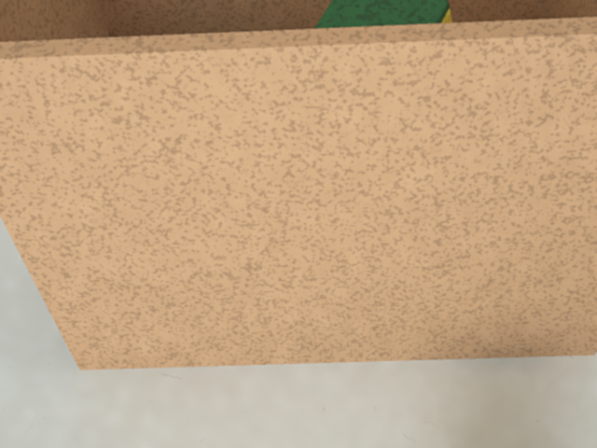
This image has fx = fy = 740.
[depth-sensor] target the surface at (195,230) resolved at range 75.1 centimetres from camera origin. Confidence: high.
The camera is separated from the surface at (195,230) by 75.1 centimetres.
